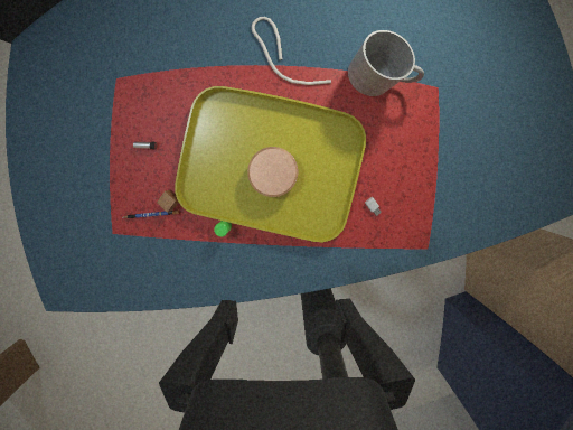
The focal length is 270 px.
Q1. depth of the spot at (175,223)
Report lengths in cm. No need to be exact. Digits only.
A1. 49

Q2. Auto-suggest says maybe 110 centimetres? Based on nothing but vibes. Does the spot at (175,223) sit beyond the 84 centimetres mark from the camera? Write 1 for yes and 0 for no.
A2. 0

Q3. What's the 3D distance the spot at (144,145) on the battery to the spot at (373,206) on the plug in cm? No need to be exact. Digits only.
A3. 45

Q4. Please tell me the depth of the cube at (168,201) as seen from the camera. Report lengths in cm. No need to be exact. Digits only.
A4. 45

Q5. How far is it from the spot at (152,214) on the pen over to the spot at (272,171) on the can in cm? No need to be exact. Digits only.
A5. 25

